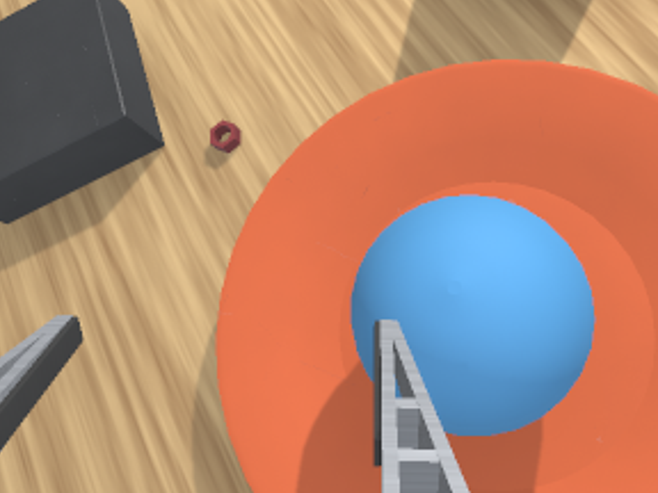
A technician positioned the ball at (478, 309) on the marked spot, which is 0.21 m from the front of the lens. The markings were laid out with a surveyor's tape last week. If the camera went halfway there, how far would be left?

It works out to 0.105 m.

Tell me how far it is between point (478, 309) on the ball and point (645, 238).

It comes to 0.131 m.

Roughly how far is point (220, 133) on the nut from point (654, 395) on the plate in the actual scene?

0.285 m

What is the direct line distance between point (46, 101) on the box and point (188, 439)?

It comes to 0.228 m.

